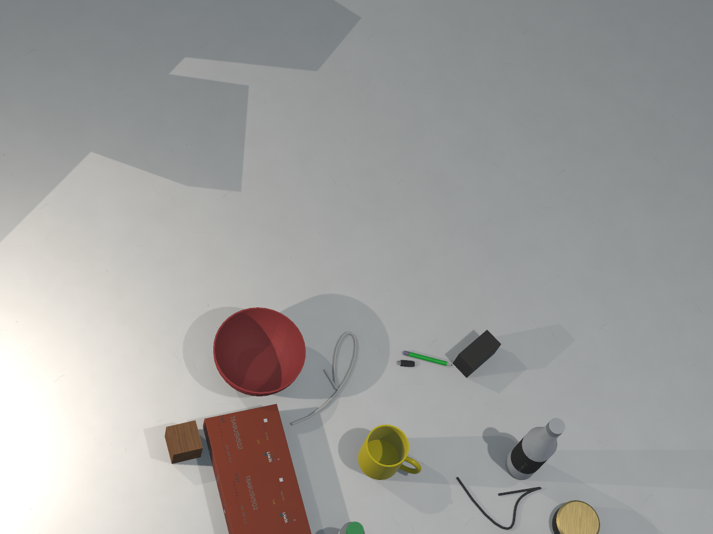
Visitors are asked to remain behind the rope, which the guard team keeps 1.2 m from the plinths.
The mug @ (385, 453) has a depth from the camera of 2.58 m.
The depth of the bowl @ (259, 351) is 2.62 m.
